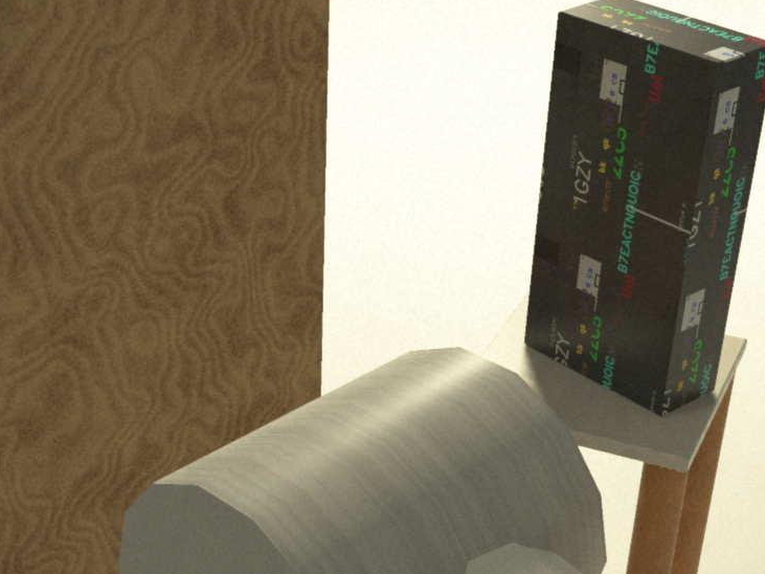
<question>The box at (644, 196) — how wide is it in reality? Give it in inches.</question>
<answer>Approximately 3.8 inches.</answer>
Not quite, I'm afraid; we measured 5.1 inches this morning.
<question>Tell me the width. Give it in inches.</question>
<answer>5.1 inches wide.</answer>
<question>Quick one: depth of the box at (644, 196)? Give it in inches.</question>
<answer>37.3 inches.</answer>
